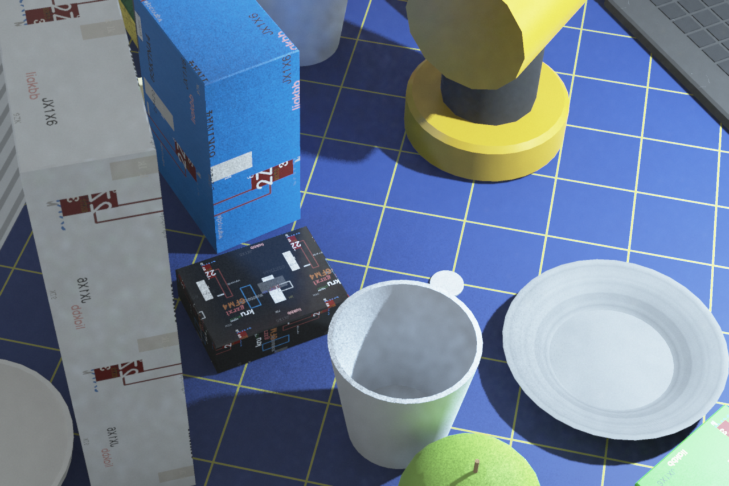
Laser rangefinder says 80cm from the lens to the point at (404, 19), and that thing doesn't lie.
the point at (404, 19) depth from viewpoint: 80cm.
